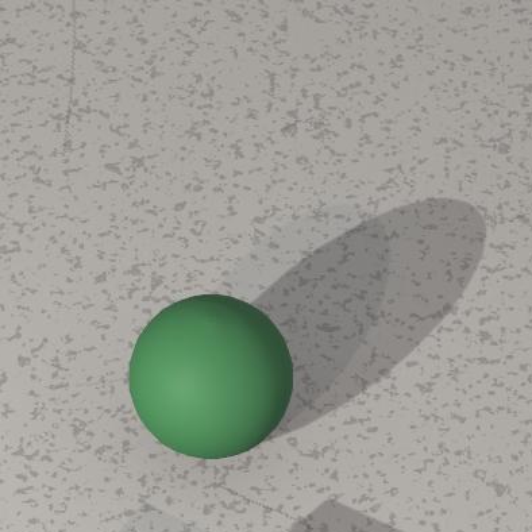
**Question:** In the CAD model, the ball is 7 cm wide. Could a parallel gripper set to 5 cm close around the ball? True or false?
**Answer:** False

